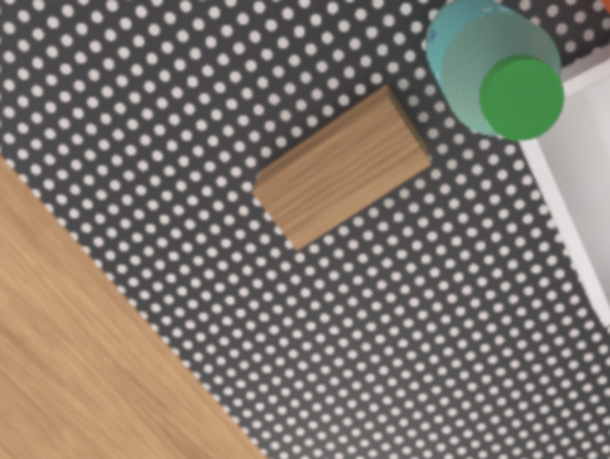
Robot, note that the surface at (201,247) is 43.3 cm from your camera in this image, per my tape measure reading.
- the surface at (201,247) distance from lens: 43.3 cm
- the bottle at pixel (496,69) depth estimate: 25.4 cm
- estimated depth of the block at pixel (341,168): 37.4 cm
